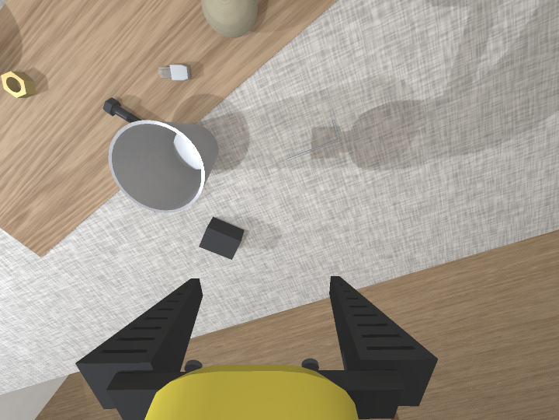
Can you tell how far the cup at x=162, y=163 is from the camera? 30.7 cm
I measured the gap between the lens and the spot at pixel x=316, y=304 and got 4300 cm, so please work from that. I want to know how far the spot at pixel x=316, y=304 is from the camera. That 4300 cm doesn't fit this picture. I'd estimate 137.1 cm.
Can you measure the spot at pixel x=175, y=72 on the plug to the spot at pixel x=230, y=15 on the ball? 9.9 cm
